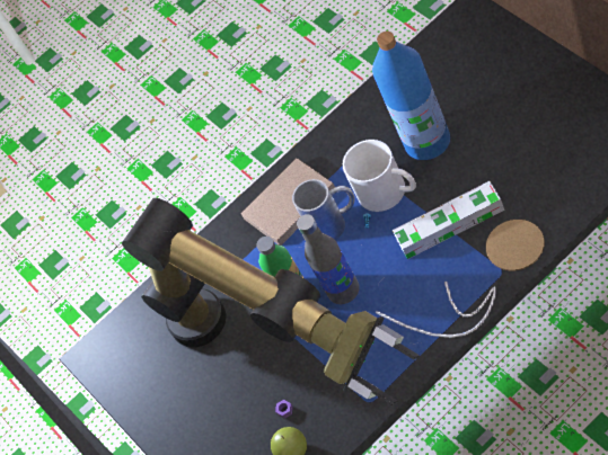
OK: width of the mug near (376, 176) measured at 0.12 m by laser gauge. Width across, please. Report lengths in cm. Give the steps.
Actual span = 12.0 cm (given)
Answer: 12.0 cm
